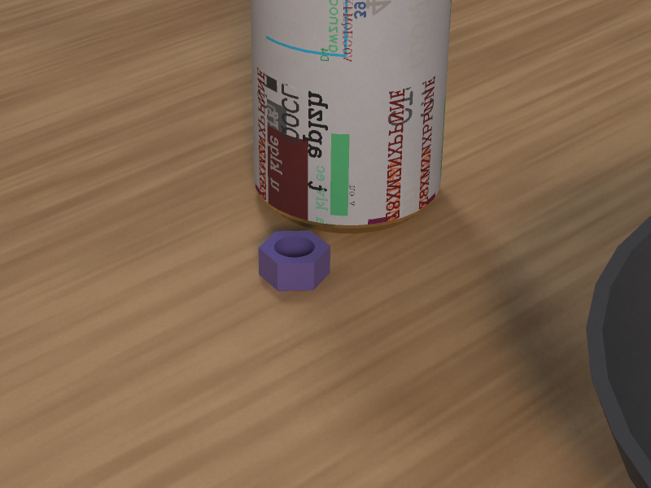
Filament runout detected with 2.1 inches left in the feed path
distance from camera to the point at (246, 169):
16.1 inches
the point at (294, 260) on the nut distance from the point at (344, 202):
1.1 inches
